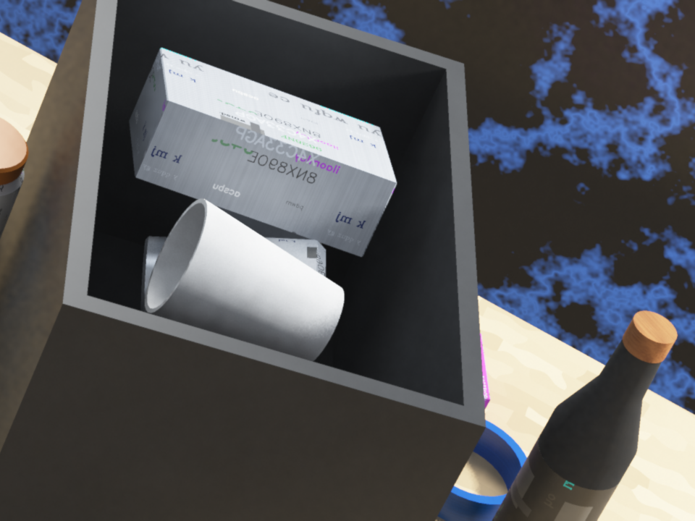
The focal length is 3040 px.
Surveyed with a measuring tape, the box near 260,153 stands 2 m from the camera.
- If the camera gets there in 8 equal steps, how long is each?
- 0.25 m.
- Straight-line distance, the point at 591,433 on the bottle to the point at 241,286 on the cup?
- ~0.26 m.
